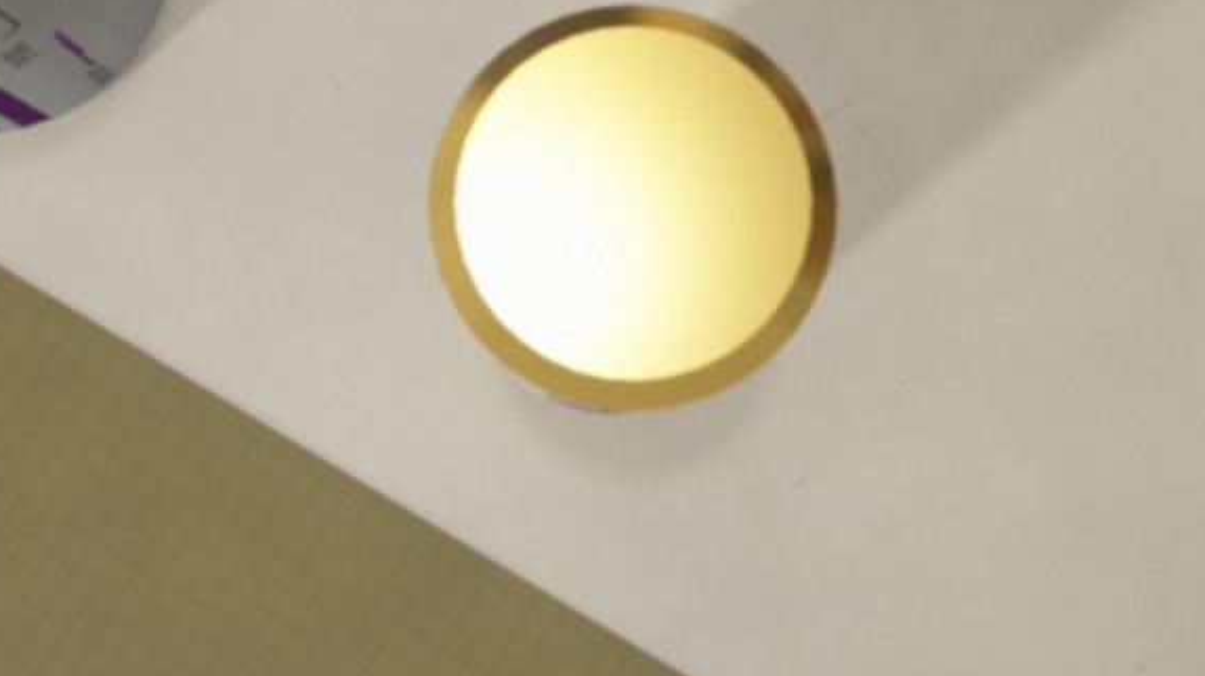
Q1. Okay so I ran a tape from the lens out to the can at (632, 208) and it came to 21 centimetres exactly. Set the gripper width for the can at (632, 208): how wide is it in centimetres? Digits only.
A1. 5.2

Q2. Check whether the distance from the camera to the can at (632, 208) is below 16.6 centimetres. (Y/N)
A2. N.

